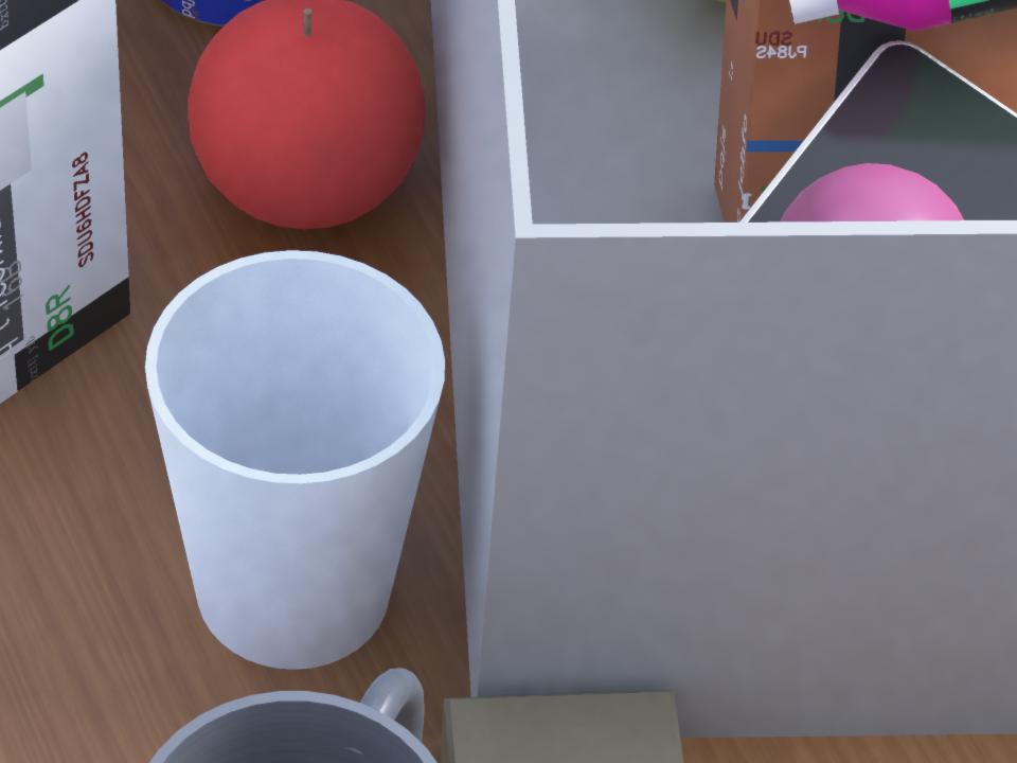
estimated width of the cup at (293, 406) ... 77 mm
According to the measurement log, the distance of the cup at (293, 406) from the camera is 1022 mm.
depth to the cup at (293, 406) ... 1022 mm
